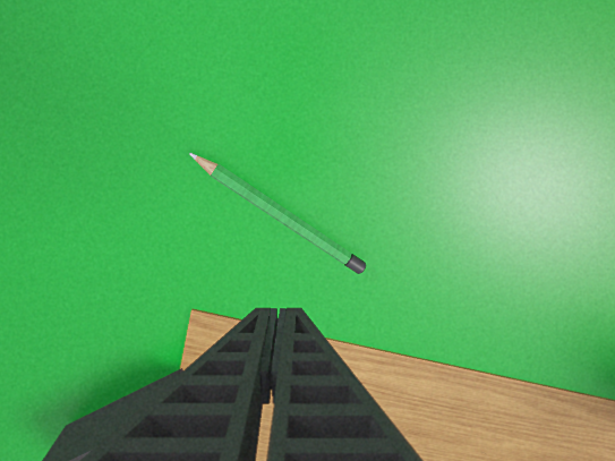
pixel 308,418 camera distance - 0.077 meters.
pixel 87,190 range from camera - 0.223 meters.
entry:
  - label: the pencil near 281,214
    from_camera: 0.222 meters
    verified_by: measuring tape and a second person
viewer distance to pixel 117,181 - 0.222 meters.
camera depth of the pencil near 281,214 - 0.222 meters.
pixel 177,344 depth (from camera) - 0.26 meters.
